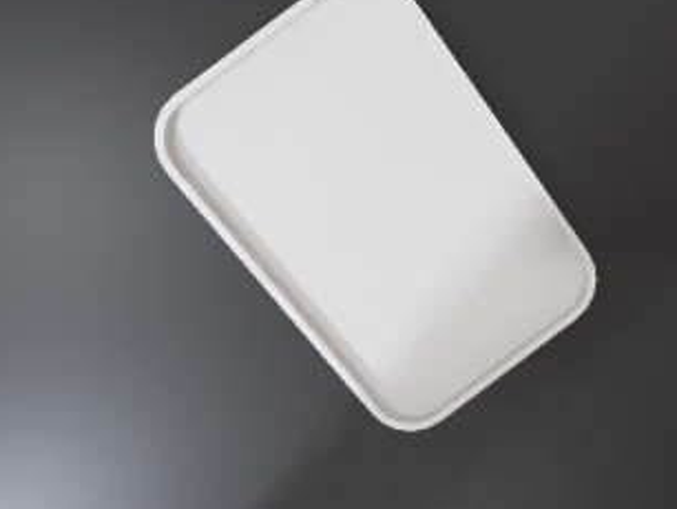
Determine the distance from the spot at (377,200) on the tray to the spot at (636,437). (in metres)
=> 0.23 m
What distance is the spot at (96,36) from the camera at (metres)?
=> 0.39 m
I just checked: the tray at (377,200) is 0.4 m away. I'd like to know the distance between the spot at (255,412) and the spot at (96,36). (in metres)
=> 0.23 m
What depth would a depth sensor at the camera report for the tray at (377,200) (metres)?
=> 0.4 m
